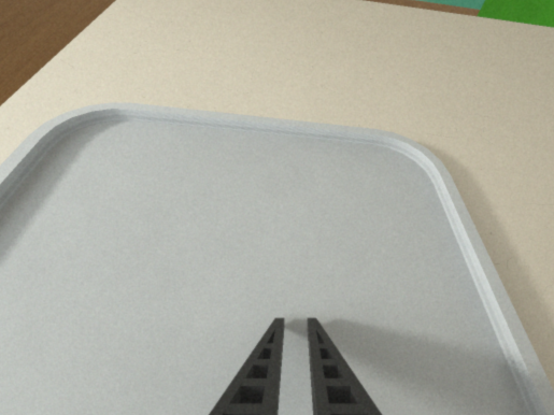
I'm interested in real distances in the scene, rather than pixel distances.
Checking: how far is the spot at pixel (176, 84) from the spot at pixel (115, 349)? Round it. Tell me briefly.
Approximately 0.22 meters.
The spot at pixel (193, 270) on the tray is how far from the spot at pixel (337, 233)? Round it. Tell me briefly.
About 0.08 meters apart.
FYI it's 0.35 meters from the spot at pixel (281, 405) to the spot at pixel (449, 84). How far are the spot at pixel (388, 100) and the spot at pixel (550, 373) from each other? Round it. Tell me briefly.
It comes to 0.24 meters.
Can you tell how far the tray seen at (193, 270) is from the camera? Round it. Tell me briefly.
The camera is 0.15 meters from the tray seen at (193, 270).
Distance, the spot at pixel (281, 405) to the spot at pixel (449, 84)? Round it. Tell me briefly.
0.35 meters, going by the figure you gave.
